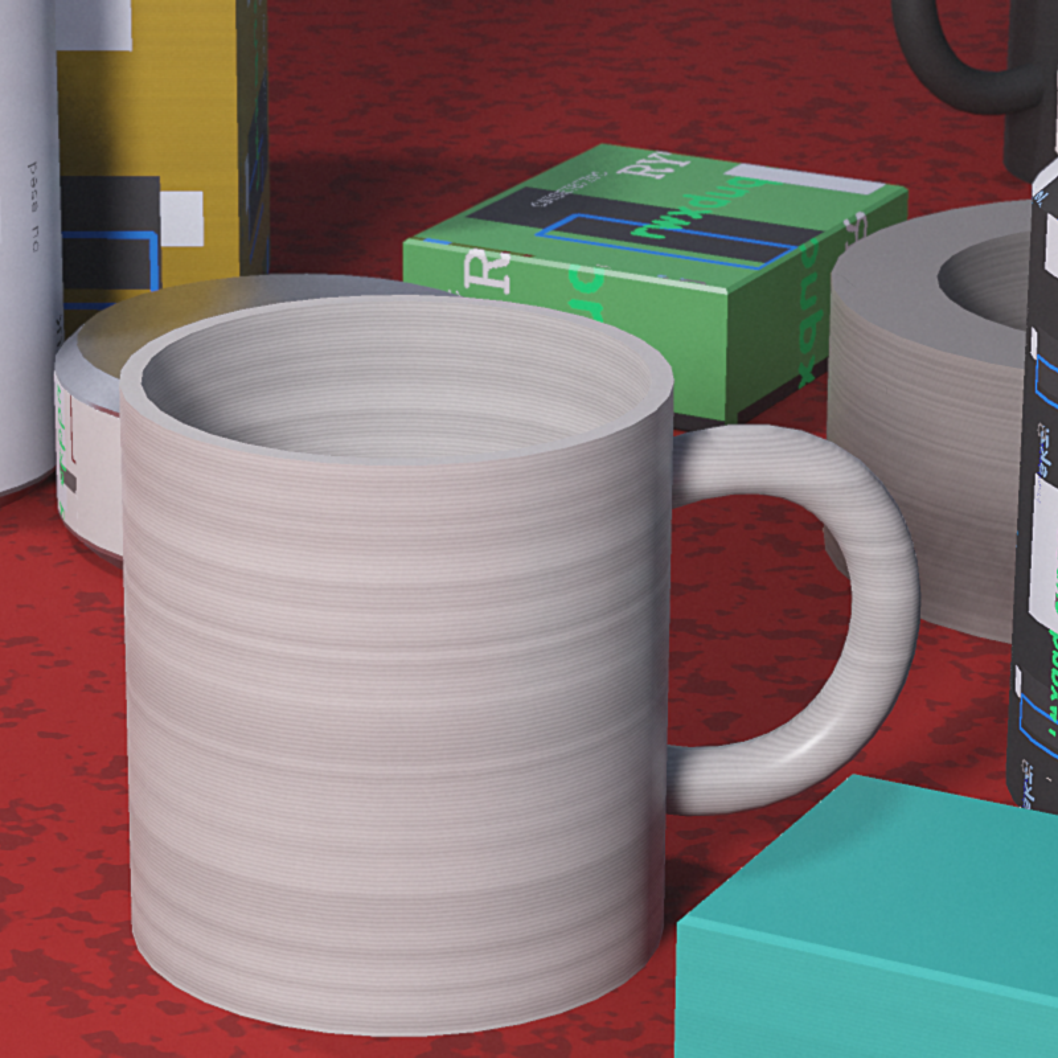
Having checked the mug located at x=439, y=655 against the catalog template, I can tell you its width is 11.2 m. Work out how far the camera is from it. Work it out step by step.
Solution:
11.2 m can't be right, so I'll go by the picture.
Actual span ≈ 11.2 cm
Endpoints: (125, 671), (913, 653)
Span in pixels = √((913 − 125)² + (671 − 653)²) = 788 px
Focal length ≈ 4620 px
Distance from the camera = focal length × actual span ÷ span in pixels = 4620 × 11.2 ÷ 788 = 65.7 cm
